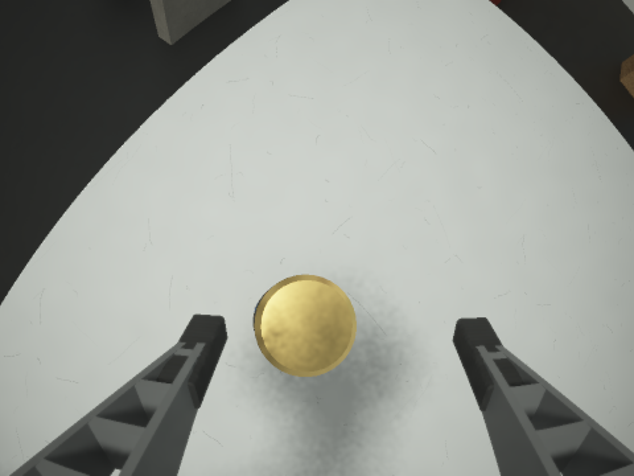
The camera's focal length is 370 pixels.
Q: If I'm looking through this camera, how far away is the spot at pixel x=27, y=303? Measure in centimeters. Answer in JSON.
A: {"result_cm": 29.7}
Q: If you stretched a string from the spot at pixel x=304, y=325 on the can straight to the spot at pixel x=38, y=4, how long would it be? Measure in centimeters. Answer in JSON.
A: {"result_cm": 221.1}
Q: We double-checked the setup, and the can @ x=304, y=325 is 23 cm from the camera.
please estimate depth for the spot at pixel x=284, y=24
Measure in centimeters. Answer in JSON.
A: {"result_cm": 41.3}
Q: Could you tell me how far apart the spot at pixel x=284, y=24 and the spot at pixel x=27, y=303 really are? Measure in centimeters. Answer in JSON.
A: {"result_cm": 43.6}
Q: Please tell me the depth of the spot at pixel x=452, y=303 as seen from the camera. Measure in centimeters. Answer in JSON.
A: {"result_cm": 38.4}
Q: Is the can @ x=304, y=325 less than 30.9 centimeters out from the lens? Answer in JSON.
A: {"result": true}
